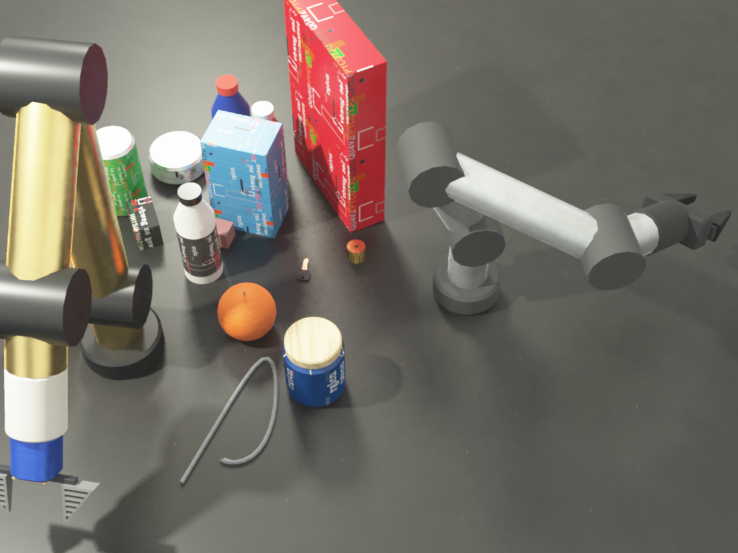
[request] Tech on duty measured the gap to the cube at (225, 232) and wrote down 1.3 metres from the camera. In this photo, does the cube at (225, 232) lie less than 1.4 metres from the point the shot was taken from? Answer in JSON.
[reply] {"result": true}
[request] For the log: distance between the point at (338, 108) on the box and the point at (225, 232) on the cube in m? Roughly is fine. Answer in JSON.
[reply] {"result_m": 0.2}
